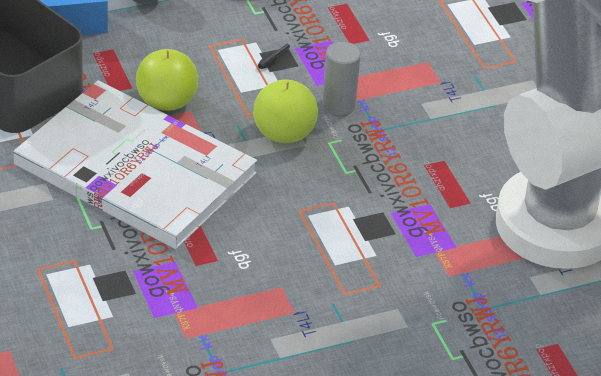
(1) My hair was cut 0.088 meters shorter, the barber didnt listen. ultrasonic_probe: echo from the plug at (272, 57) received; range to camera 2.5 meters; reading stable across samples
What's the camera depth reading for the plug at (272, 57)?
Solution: 2.5 meters
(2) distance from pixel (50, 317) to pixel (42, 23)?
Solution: ~0.39 meters
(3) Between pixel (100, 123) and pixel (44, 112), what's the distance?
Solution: ~0.06 meters
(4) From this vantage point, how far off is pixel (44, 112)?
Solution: ~2.41 meters
